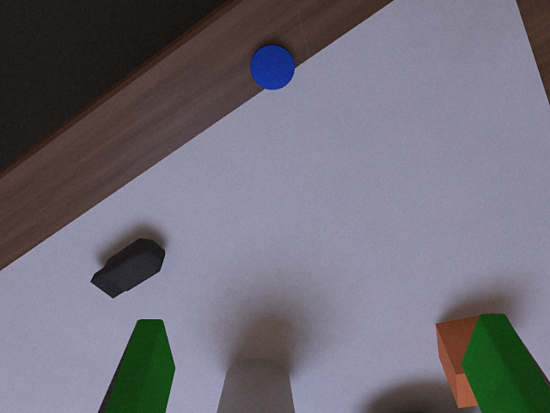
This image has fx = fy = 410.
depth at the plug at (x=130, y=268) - 22.1 cm
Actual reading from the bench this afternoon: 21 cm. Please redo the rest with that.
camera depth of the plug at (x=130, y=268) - 21 cm
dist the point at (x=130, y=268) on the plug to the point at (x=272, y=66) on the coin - 12.3 cm
